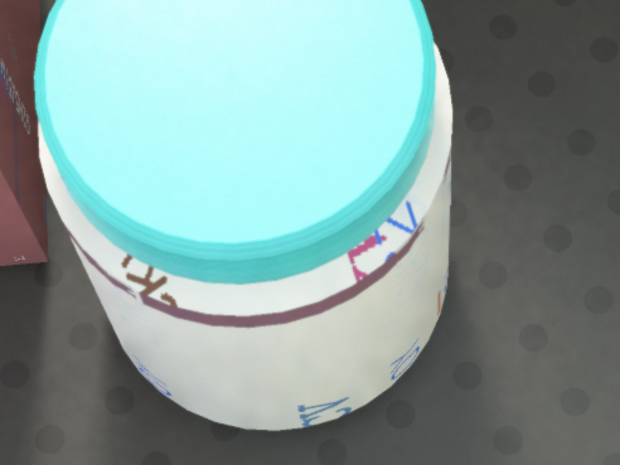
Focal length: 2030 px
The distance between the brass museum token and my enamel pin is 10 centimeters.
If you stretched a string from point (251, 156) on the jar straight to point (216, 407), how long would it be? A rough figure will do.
8 centimeters

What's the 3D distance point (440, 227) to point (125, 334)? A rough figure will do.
6 centimeters

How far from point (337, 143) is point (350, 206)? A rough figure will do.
1 centimeter

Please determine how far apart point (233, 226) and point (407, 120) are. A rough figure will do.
3 centimeters

